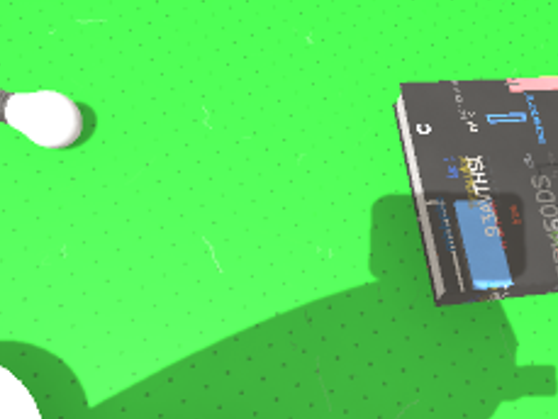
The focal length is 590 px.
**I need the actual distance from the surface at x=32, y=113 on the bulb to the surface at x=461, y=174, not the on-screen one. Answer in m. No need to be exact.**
approximately 0.22 meters

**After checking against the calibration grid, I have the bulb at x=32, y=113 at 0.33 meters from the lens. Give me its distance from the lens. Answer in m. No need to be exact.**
0.33 meters

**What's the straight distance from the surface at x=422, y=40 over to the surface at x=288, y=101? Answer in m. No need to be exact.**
approximately 0.1 meters

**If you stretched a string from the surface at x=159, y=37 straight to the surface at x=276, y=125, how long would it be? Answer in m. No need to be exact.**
approximately 0.09 meters

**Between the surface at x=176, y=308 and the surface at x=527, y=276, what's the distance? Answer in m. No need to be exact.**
approximately 0.19 meters

